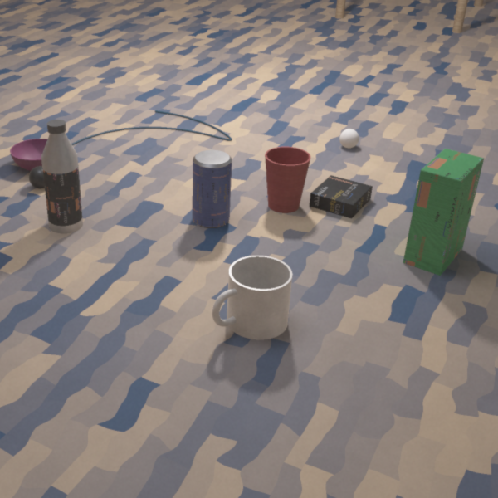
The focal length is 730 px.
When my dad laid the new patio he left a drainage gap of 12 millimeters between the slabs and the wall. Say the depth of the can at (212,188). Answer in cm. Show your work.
True span ≈ 6.3 cm
Edges: (193, 188), (230, 189)
Span in pixels = √((230 - 193)² + (189 - 188)²) = 37 px
Distance from the camera = focal length × true span / span in pixels = 730 × 6.3 / 37 = 124.3 cm
